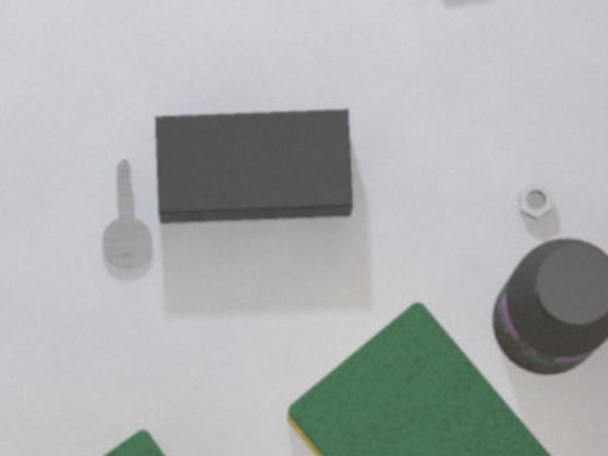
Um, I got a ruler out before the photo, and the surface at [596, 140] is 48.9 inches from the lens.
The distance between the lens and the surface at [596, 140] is 48.9 inches.
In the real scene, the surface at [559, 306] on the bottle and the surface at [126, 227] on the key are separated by 8 inches, point to point.
